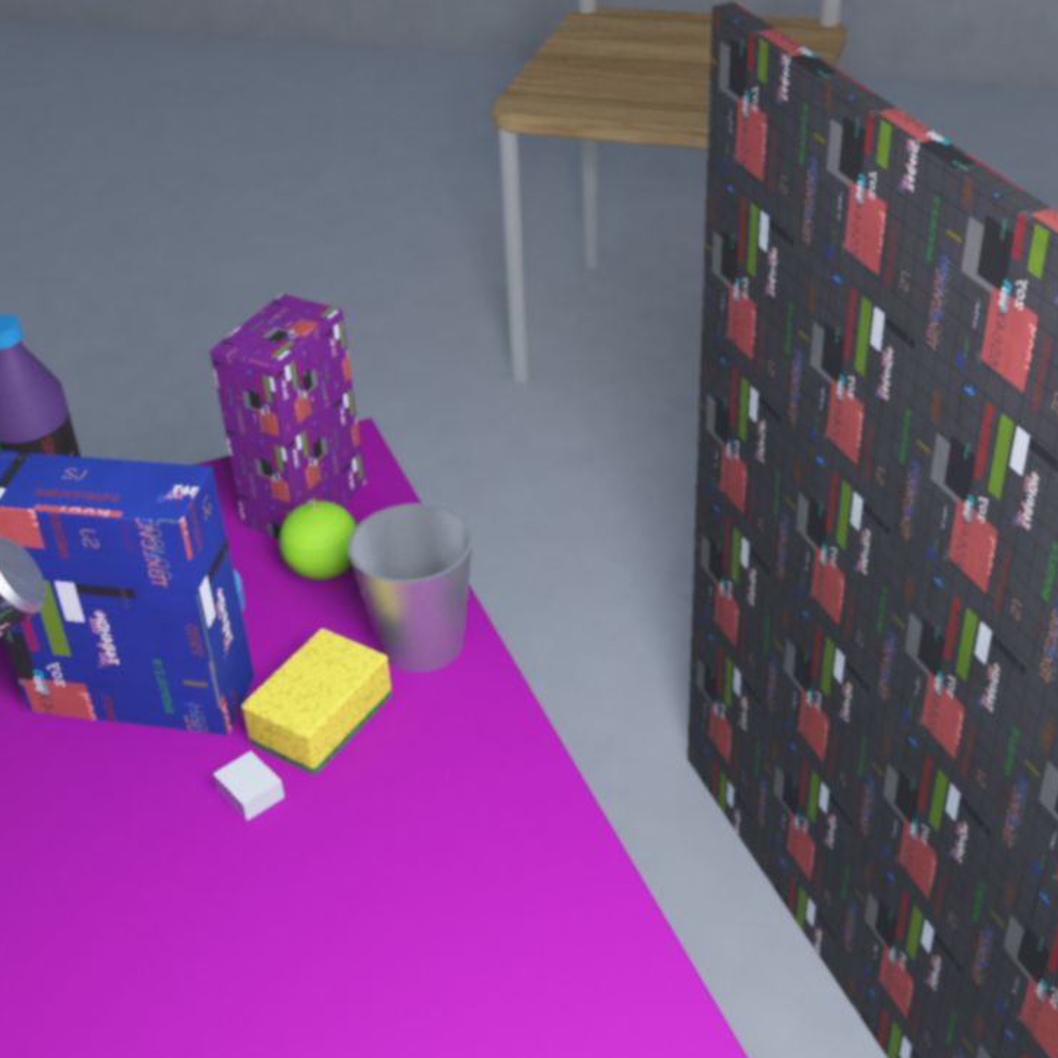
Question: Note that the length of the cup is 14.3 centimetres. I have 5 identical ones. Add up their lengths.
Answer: 71.5 centimetres

